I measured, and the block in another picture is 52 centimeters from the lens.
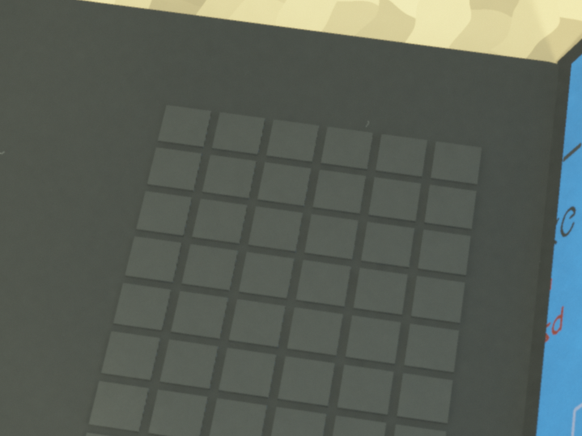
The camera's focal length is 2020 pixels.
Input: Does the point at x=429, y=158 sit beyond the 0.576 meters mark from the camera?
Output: yes
